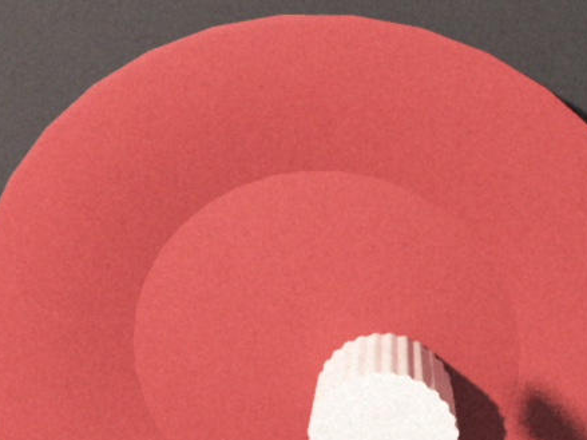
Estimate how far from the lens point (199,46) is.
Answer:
21 centimeters.
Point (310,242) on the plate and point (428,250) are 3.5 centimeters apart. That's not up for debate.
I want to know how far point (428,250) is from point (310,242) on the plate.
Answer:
3.5 centimeters.
